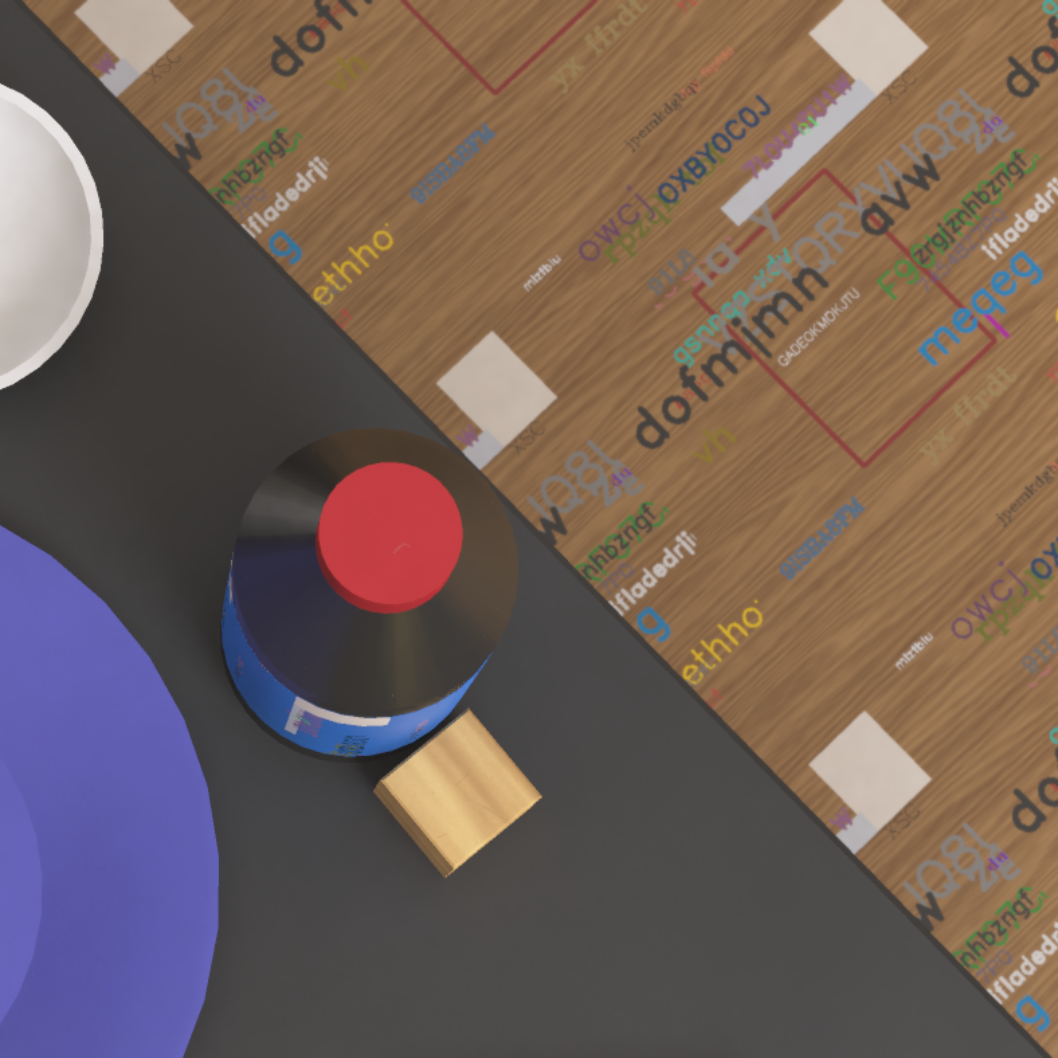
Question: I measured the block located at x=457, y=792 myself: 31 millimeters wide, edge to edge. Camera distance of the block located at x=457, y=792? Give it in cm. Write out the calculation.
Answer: Real size: about 3.1 cm, as given
Opposite edges: (408, 832), (506, 751)
Apparent size = sqrt((506 - 408)^2 + (832 - 751)^2) = 127 px
Focal length: about 4150 px
Depth = focal length * real size / apparent size = 4150 * 3.1 / 127 = 101.3 cm
